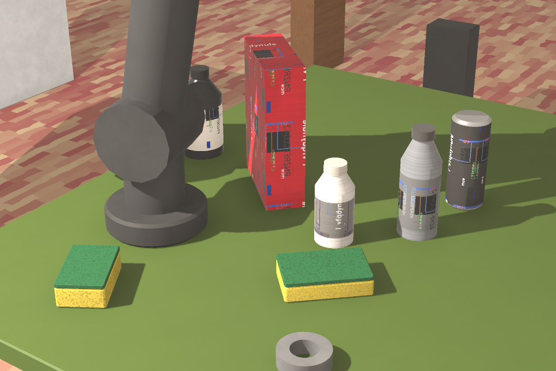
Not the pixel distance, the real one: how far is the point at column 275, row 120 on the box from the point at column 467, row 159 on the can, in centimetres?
26.8 centimetres or so.
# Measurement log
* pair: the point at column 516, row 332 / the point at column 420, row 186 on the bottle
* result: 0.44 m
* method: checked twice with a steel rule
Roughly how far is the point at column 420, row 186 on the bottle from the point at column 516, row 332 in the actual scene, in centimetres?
It comes to 44 centimetres.
